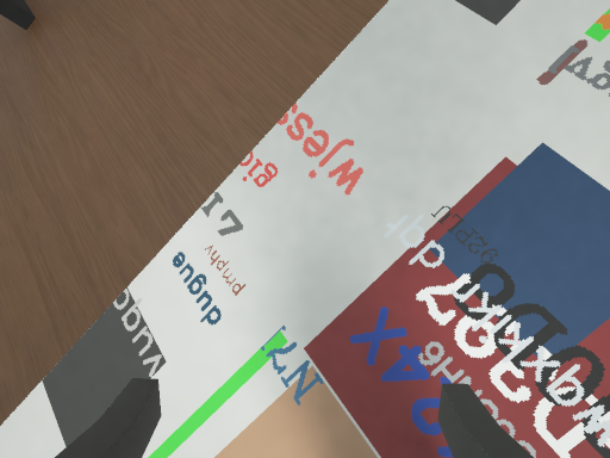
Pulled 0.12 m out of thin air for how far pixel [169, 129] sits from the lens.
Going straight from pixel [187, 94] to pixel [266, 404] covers 1.379 m.
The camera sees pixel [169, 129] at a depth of 1.449 m.
